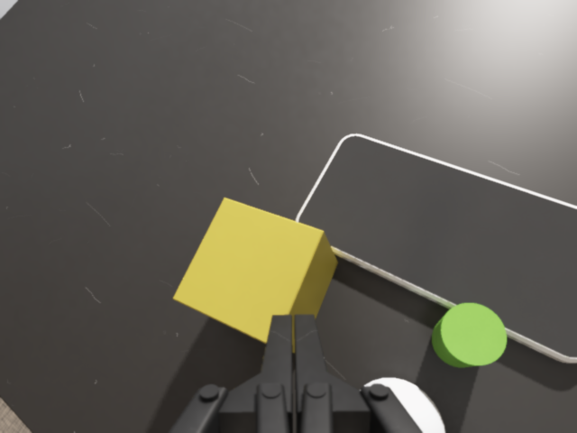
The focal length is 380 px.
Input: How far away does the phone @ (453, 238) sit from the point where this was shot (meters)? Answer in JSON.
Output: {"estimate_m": 0.196}
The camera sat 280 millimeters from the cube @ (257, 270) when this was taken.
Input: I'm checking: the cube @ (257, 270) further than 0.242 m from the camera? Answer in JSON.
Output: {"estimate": true}
